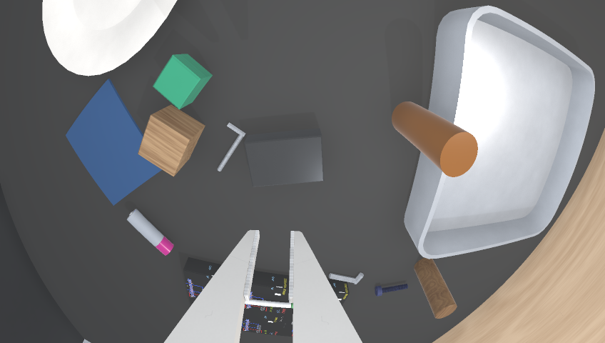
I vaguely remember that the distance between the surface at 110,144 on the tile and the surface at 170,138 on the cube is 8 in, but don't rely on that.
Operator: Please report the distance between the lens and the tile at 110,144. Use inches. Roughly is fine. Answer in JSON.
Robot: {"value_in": 8}
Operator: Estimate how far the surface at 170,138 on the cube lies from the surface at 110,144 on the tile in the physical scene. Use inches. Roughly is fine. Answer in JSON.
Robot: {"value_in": 4}
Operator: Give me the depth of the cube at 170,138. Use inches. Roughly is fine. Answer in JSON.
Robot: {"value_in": 6}
